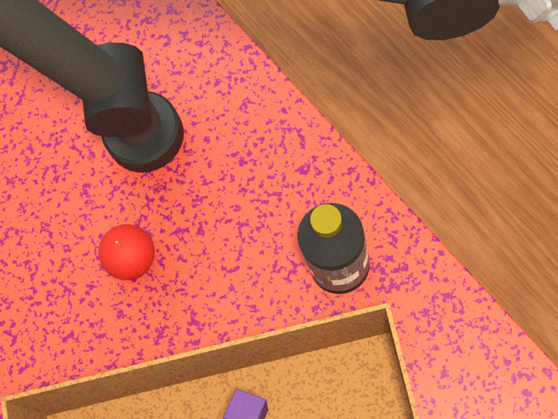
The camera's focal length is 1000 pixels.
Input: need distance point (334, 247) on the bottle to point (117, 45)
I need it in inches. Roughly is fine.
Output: 13 inches
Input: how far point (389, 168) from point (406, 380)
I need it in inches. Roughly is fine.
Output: 38 inches
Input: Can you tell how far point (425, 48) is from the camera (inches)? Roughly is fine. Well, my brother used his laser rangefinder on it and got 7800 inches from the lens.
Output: Roughly 77 inches. The 7800 inches figure must have the wrong number or unit.
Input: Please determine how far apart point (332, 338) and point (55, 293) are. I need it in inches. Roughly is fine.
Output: 13 inches
